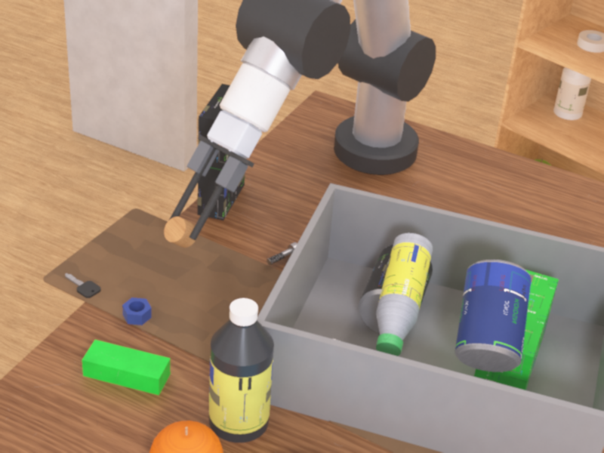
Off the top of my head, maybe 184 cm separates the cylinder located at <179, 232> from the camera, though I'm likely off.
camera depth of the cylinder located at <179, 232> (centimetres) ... 142
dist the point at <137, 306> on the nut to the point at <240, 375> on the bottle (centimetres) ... 27
